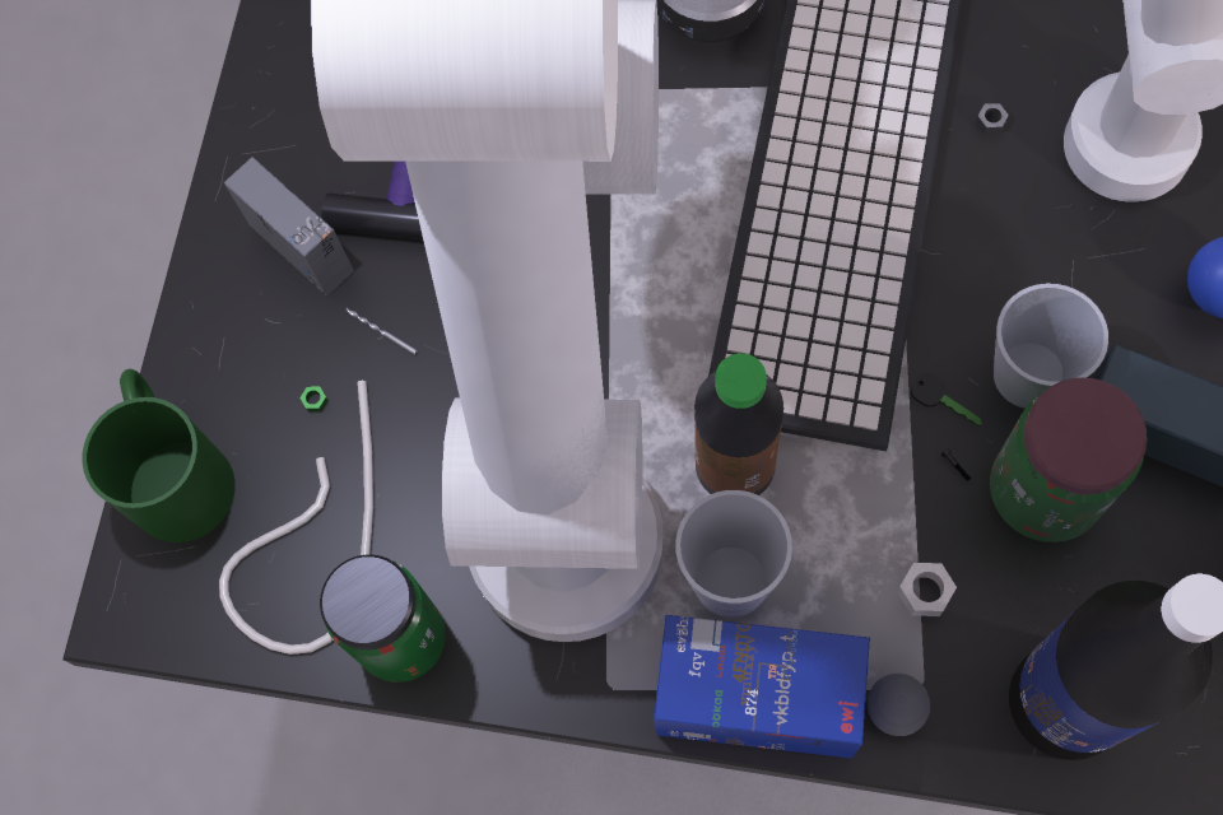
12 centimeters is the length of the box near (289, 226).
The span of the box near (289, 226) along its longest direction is 12 centimeters.
